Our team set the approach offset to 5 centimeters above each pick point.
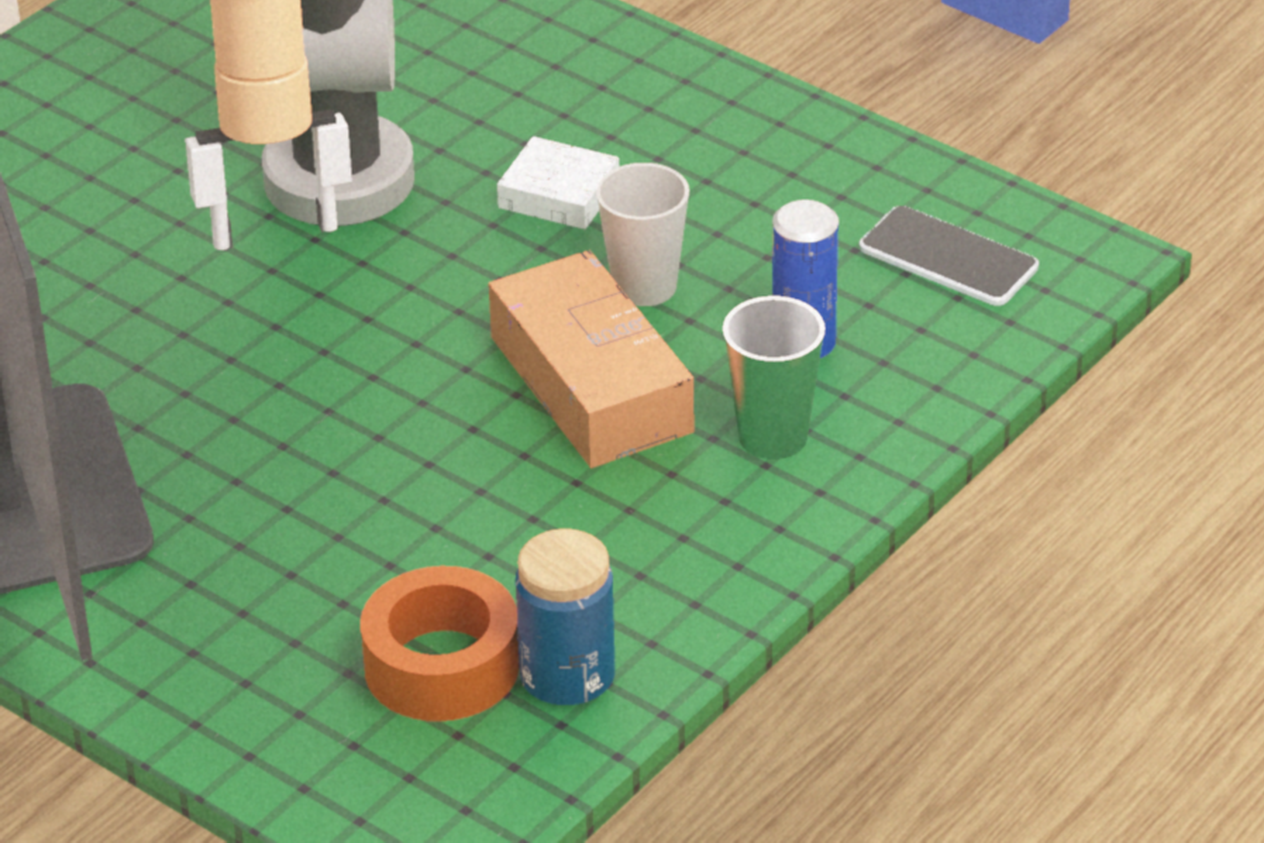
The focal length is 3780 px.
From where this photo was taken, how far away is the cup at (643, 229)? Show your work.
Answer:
Physical size ≈ 11.8 cm
Edges: (642, 164), (642, 305)
Apparent size = 305 − 164 = 141 px
Distance from the camera = focal length × physical size ÷ apparent size = 3780 × 11.8 ÷ 141 = 316.3 cm
